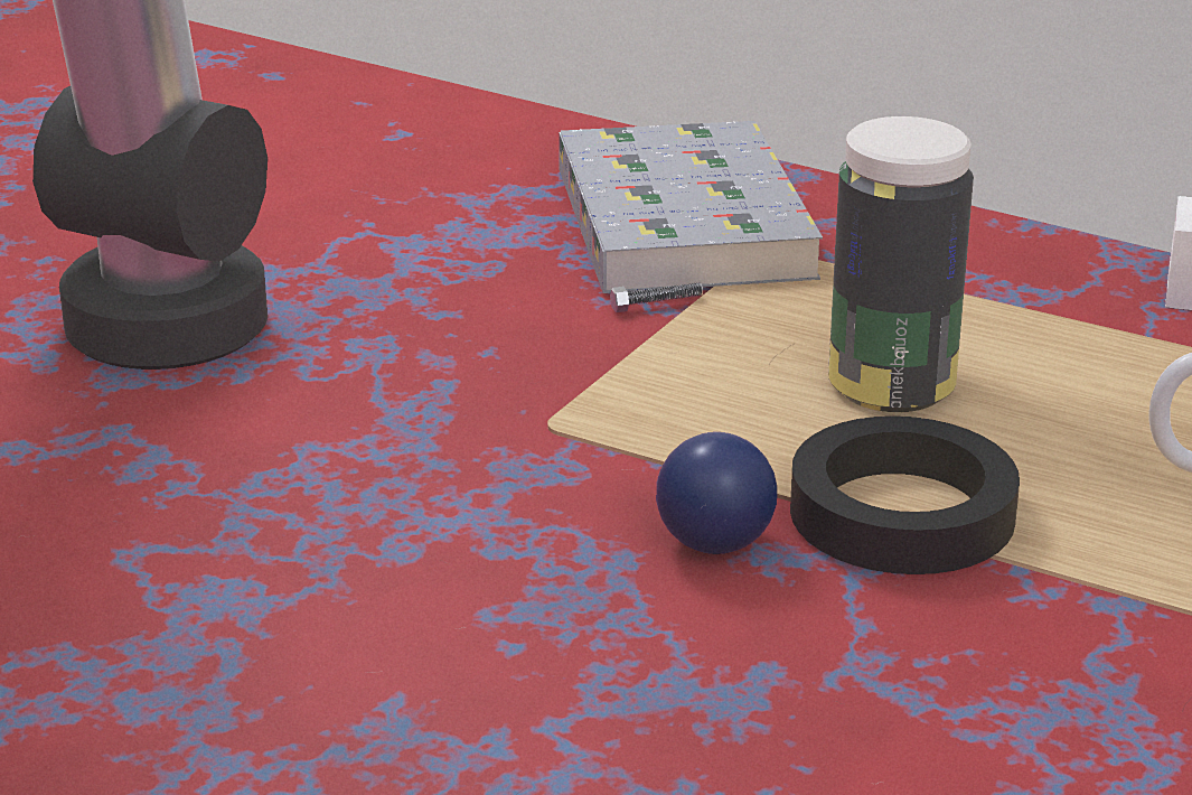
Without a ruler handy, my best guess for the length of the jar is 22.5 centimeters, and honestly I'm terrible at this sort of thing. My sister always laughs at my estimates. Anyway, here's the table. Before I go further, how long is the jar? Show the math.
Depth ≈ 115.2 cm
Opposite edges: (886, 411), (911, 117)
Size in pixels = √((911 - 886)² + (411 - 117)²) = 295 px
Focal length ≈ 2240 px
Physical size = depth · size in pixels / focal length = 115.2 · 295 / 2240 = 15.2 cm
